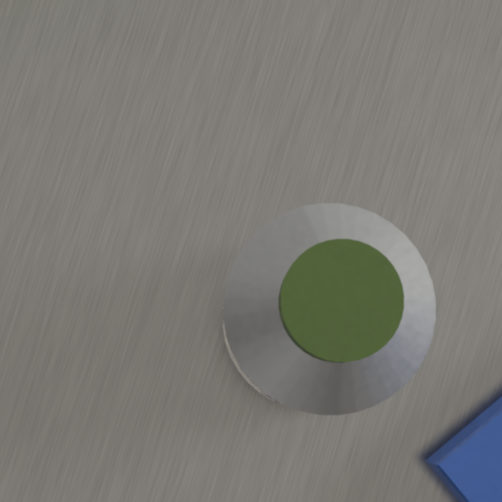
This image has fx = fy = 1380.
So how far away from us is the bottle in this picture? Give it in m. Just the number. 0.333
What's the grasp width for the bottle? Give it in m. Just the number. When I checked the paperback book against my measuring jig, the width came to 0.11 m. 0.057
